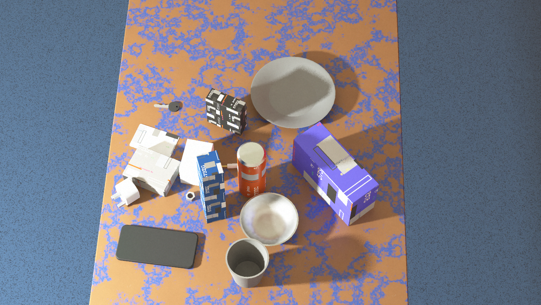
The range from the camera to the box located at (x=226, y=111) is 1.9 meters.
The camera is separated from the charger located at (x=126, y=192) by 1.8 meters.
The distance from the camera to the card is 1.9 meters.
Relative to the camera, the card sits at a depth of 1.9 meters.
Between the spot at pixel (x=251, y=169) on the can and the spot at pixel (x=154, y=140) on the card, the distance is 0.3 meters.
